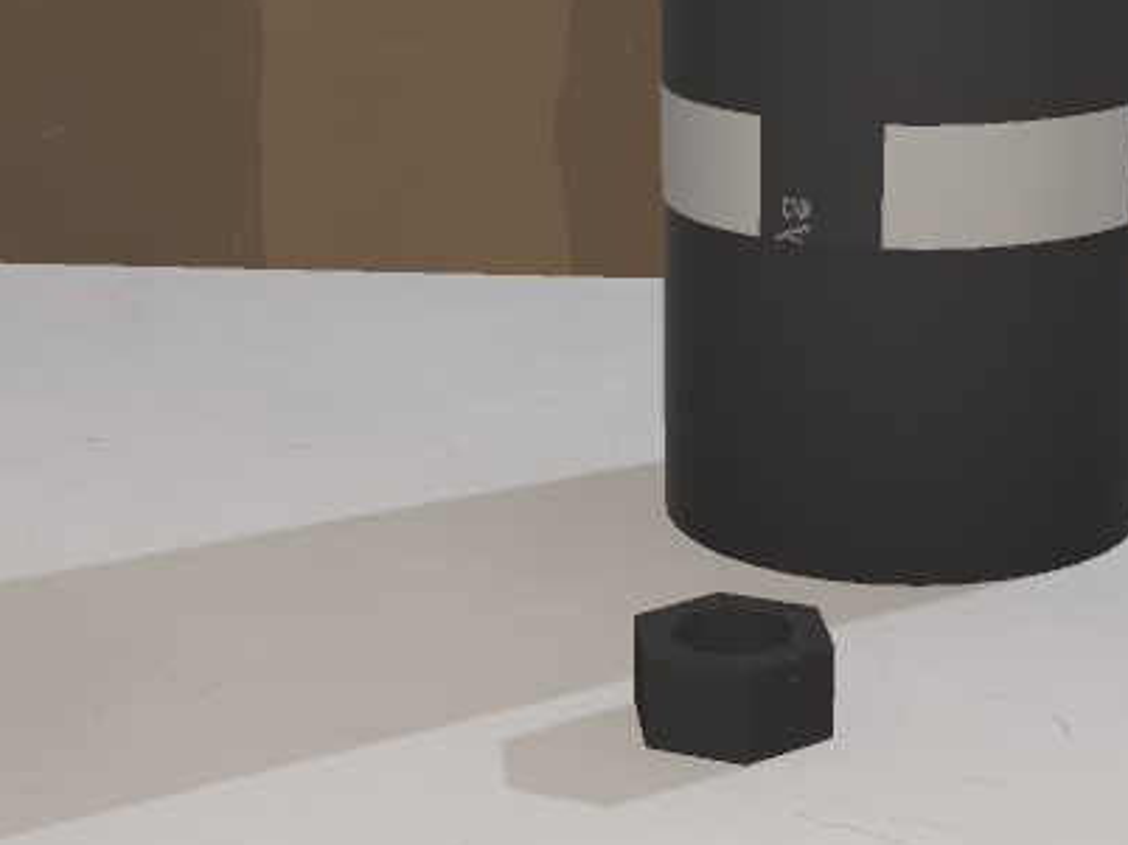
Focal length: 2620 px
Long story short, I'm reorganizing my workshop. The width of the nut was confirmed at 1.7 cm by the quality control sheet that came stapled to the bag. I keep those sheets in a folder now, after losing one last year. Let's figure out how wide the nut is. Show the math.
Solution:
Real size ≈ 1.7 cm, as given
No estimate is needed, so the answer is 1.7 cm.
